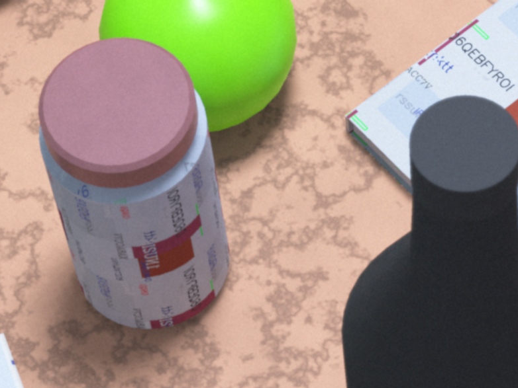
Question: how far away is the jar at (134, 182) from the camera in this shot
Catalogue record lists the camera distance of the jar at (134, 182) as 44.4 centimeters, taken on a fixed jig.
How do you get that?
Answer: Depth = 44.4 cm (given)
There's nothing to calculate: the depth is 44.4 cm.
